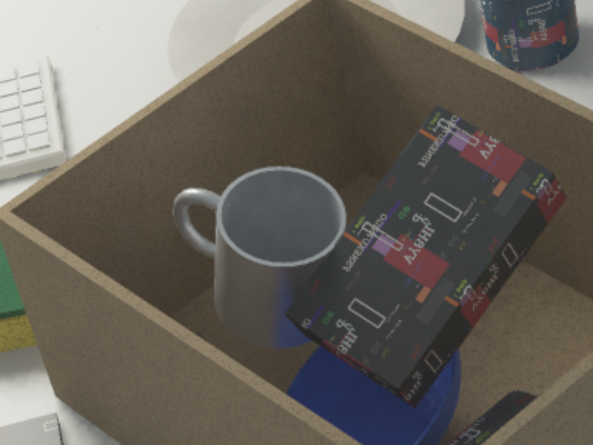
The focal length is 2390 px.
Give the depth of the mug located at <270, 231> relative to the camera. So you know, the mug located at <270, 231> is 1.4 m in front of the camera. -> Depth: 1.4 m.
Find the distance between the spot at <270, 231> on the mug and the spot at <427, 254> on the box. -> Straight line: 0.13 m.
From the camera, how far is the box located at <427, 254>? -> That's 1.31 m.
